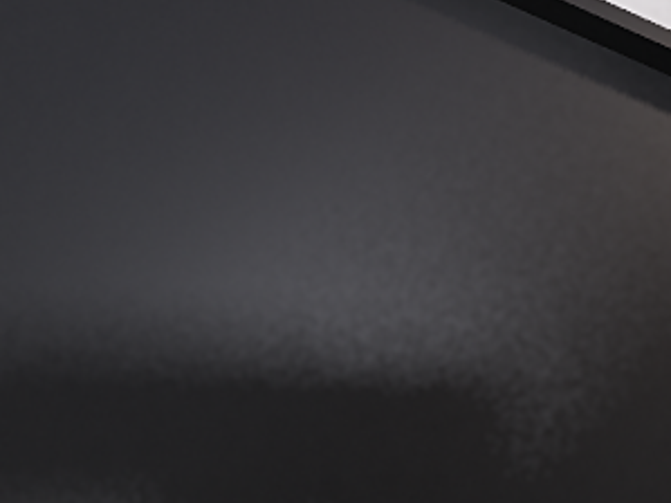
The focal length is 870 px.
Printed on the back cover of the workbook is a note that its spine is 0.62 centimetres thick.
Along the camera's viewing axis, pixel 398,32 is 14.6 centimetres out.
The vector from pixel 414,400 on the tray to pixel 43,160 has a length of 6.5 centimetres.
